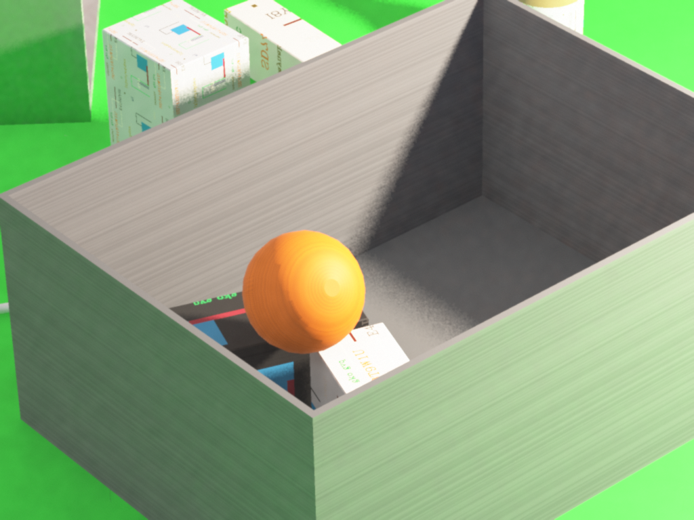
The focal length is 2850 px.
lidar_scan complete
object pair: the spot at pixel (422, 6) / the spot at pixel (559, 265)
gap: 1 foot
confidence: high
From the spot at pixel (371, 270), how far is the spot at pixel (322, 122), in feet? 0.3 feet
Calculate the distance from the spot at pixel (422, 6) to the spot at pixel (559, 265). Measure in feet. 1 foot
